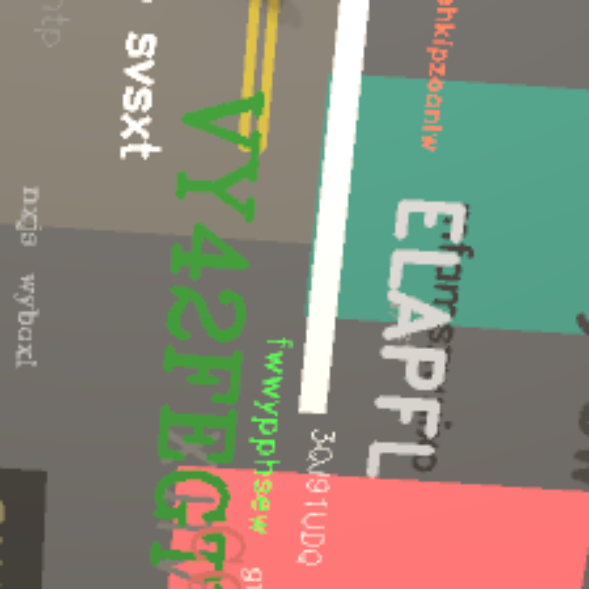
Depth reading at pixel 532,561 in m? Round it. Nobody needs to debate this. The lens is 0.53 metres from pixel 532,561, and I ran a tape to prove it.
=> 0.53 metres
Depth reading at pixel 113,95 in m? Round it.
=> Approx. 0.44 metres
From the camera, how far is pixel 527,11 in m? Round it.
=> Approx. 0.45 metres
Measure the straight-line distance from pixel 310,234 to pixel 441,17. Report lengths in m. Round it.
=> Approx. 0.1 metres
